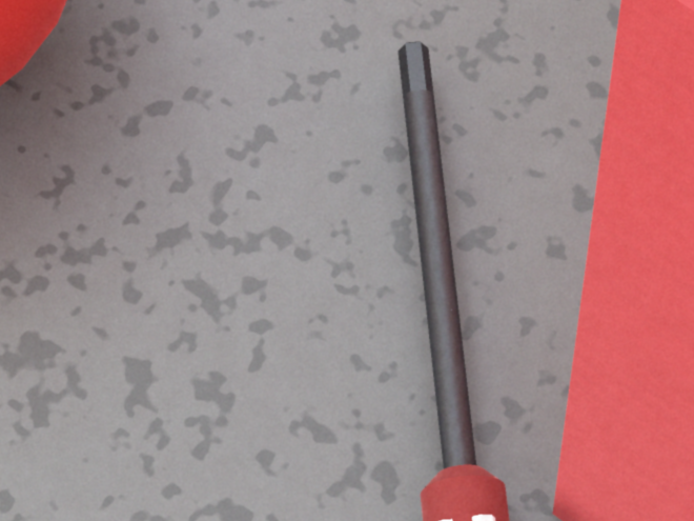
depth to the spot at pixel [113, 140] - 17.6 in
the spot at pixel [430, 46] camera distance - 17.9 in
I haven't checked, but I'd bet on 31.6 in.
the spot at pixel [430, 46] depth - 17.9 in
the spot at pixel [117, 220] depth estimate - 17.4 in
